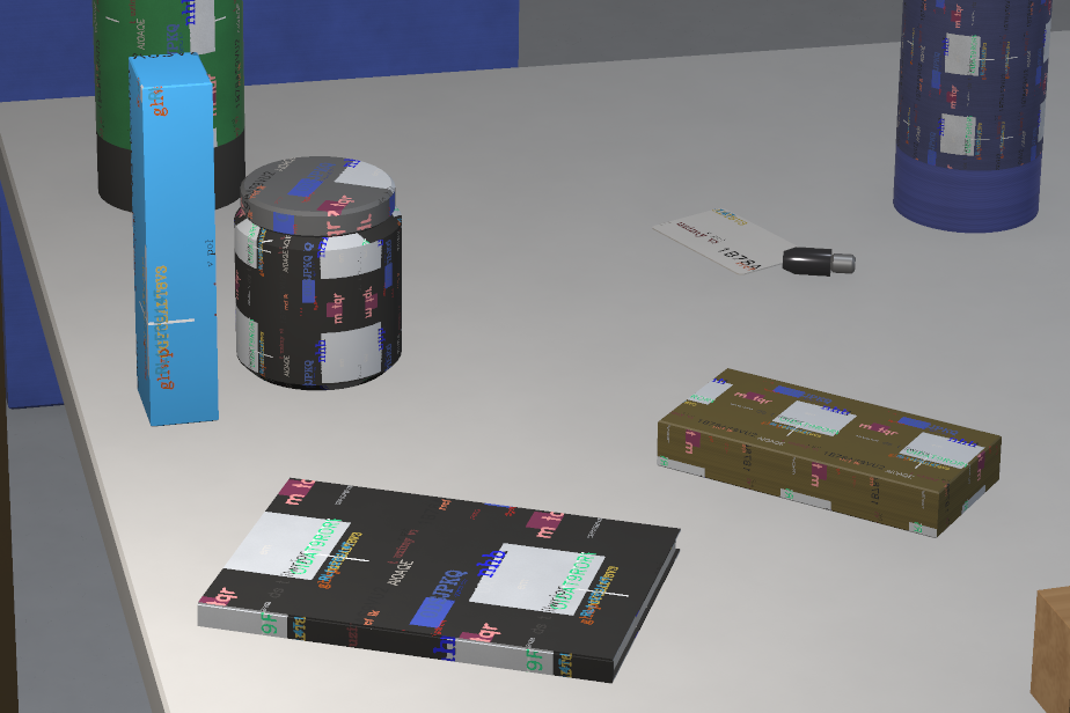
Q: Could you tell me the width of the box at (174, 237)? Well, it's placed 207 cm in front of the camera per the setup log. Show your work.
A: Distance from the camera ≈ 207.0 cm, as given
Edges: (133, 240), (214, 238)
Size in the image = sqrt((214 - 133)^2 + (240 - 238)^2) = 81 px
Focal length ≈ 4000 px
Actual size = distance from the camera * size in the image / focal length = 207.0 * 81 / 4000 = 4.2 cm
